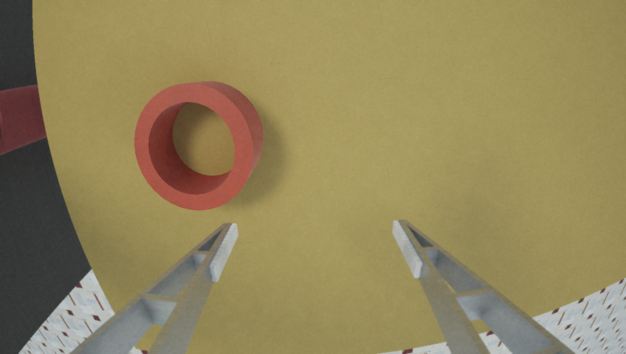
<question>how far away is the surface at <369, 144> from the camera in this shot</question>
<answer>10.8 in.</answer>
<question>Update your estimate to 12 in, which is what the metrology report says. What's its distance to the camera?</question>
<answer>12 in.</answer>
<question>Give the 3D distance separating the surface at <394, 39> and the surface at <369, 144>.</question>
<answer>4.3 in.</answer>
